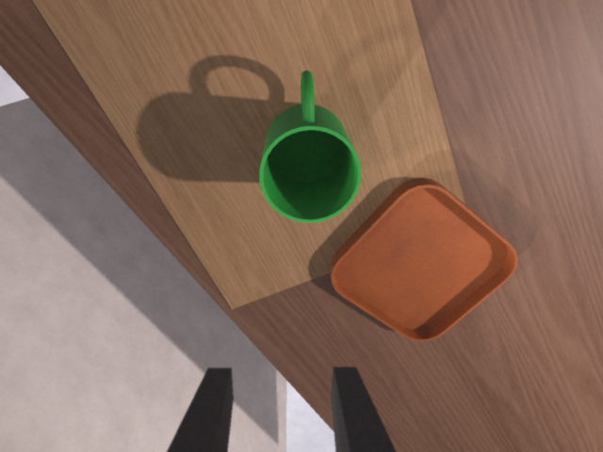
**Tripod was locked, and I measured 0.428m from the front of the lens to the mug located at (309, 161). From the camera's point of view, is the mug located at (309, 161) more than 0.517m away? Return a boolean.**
false

